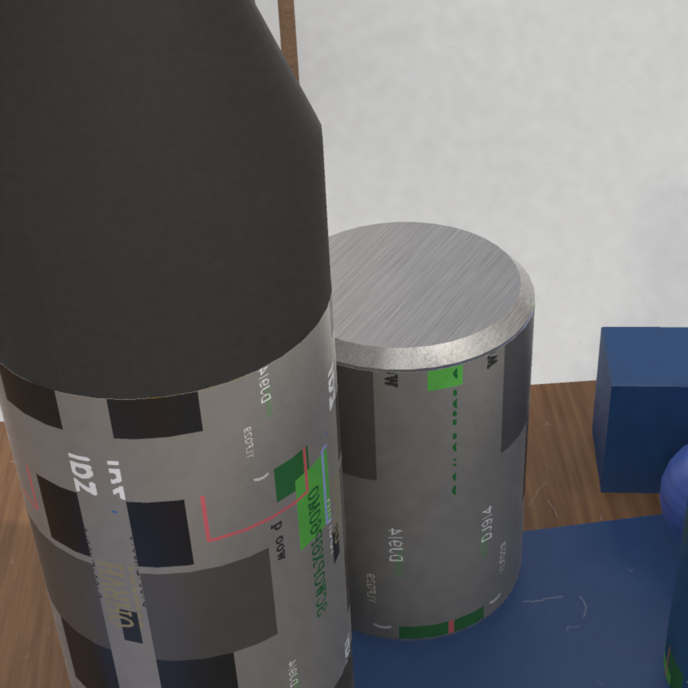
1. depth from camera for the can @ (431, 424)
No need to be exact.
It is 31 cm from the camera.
The answer is 31 cm.
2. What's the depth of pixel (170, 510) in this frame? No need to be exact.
Depth: 24 cm.
